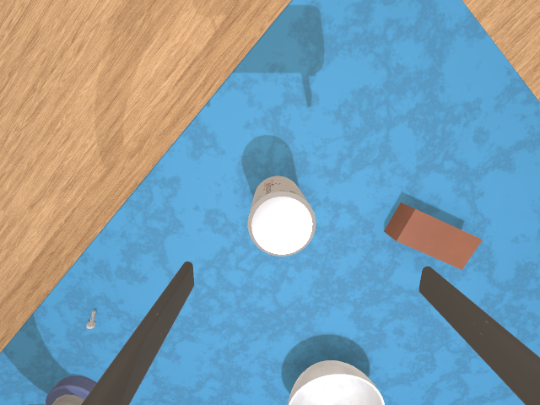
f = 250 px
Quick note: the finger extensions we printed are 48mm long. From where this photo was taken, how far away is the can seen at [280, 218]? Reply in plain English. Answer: Somewhere near 236mm.
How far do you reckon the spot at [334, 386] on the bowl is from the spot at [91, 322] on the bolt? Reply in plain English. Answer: Estimated: 412mm.
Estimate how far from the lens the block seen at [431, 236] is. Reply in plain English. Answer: About 332mm from the camera.
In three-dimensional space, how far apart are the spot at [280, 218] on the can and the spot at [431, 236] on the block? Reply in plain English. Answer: That's roughly 227mm.
